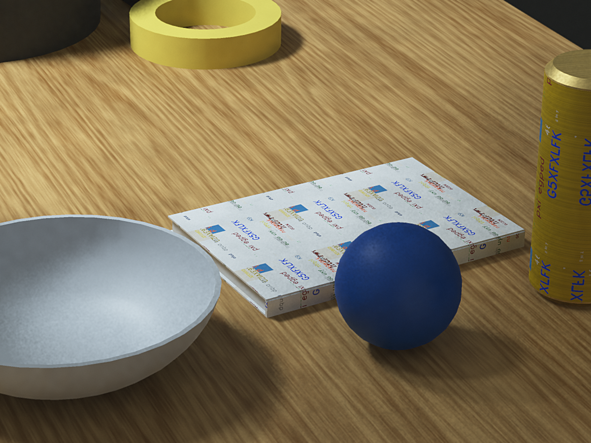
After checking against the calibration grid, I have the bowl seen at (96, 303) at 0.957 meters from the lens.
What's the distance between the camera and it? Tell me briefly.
Seen from the camera, the bowl seen at (96, 303) lies at a depth of 0.957 meters.
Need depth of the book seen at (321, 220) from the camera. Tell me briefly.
The camera is separated from the book seen at (321, 220) by 1.042 meters.
